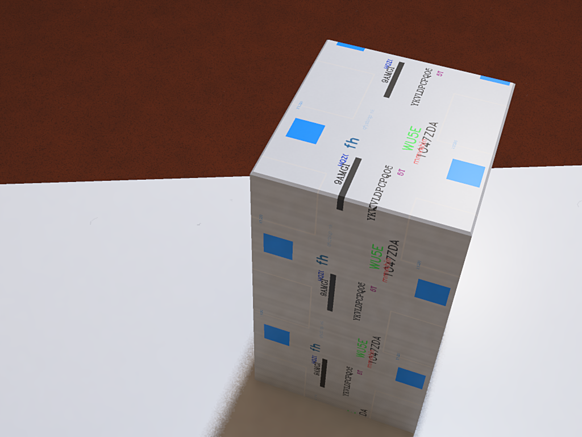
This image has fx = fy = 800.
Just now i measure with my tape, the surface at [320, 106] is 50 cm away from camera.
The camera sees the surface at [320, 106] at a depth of 50 cm.
